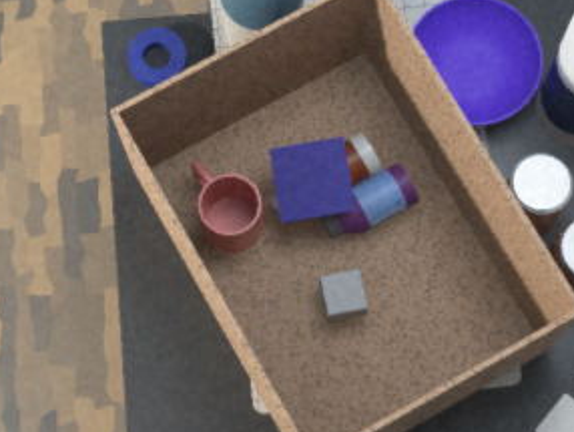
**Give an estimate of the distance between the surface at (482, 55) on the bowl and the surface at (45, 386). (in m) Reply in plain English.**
Straight line: 1.06 m.

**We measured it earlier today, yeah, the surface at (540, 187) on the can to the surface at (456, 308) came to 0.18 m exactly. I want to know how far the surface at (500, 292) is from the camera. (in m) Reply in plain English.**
1.71 m from the camera.

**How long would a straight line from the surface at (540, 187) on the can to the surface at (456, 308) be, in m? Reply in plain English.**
Based on your figure, 0.18 m.

